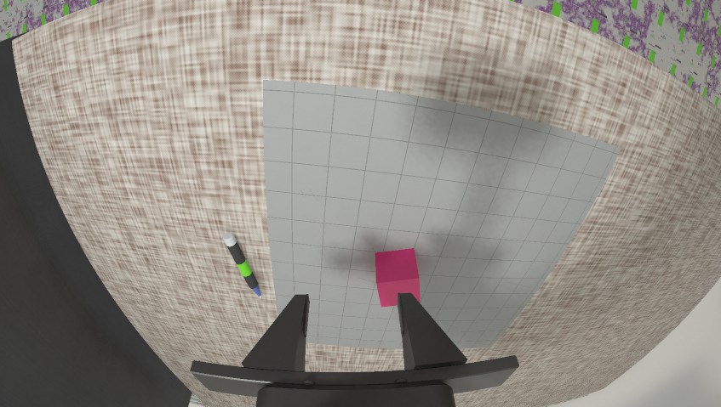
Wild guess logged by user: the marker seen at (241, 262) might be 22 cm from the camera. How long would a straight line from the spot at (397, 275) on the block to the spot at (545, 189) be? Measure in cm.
15.9 cm
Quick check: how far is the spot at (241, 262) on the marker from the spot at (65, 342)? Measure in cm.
40.8 cm
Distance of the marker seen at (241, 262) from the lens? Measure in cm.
29.4 cm
